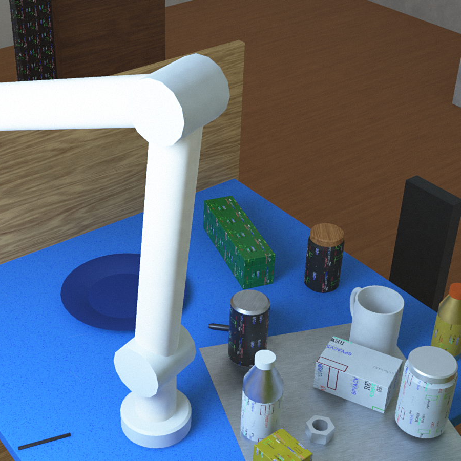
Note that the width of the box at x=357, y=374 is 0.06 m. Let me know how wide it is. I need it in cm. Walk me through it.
True size = 6.0 cm (given)
No estimate is needed, so the answer is 6.0 cm.
